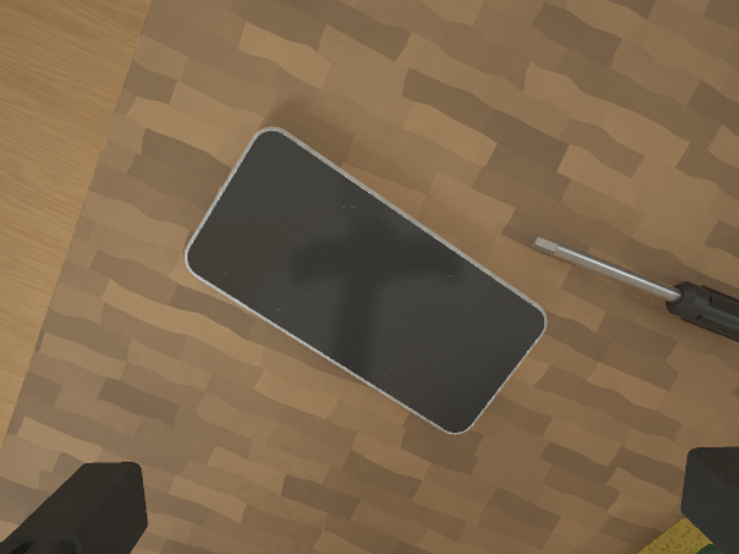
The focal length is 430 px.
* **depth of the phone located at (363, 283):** 19.7 cm
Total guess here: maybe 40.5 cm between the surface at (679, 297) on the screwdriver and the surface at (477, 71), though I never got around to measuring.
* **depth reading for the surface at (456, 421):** 21 cm
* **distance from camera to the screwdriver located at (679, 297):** 19.7 cm
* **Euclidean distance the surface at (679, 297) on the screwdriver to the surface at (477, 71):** 13.7 cm
